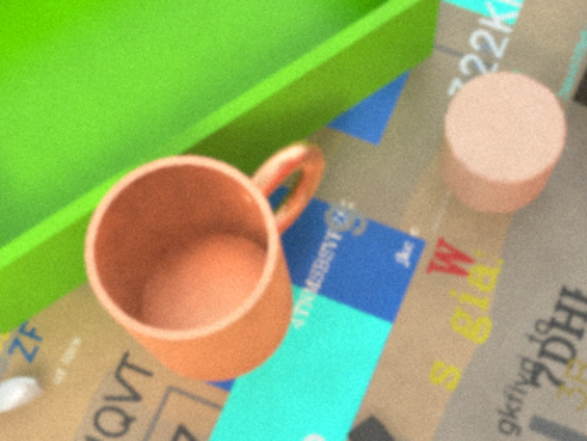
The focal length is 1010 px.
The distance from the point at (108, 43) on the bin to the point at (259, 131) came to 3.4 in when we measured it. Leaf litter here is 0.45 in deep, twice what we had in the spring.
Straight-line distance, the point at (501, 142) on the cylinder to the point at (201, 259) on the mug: 4.7 in.
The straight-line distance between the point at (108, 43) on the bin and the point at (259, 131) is 3.4 in.
